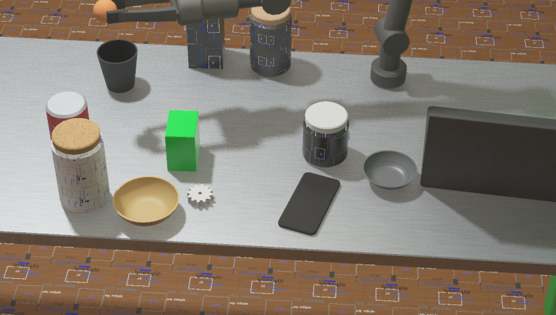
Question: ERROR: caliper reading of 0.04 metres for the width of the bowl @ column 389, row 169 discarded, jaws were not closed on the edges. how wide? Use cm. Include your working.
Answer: Depth: about 203.5 cm
Opposite edges: (362, 170), (416, 170)
Apparent size = 416 - 362 = 54 px
Focal length: about 1130 px
Physical size = depth * apparent size / focal length = 203.5 * 54 / 1130 = 9.7 cm
